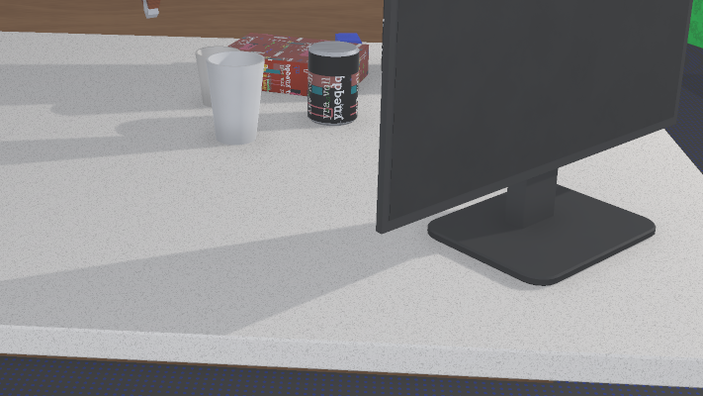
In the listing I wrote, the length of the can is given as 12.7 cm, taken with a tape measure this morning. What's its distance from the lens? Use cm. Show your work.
Physical span = 12.7 cm (as stated)
Edges: (331, 125), (334, 41)
Span in pixels = √((334 - 331)² + (125 - 41)²) = 84 px
Focal length ≈ 980 px
Depth = focal length · physical span / span in pixels = 980 · 12.7 / 84 = 148.2 cm
